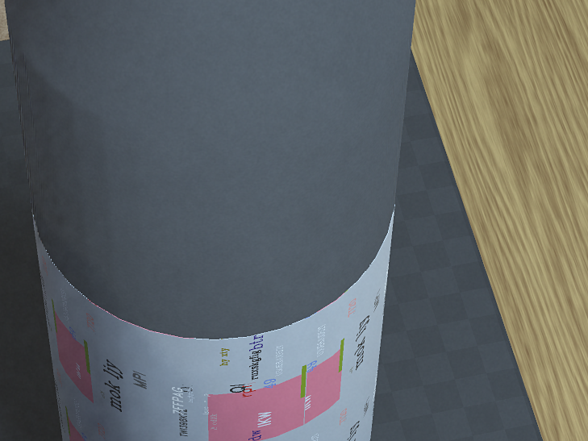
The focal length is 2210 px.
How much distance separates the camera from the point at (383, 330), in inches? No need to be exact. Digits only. 27
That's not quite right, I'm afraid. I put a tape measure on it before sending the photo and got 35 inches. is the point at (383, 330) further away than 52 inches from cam Nope.
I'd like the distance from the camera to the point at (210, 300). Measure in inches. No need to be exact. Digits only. 25
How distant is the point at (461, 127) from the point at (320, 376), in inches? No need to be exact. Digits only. 54
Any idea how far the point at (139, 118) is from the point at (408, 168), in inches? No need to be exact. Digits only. 15
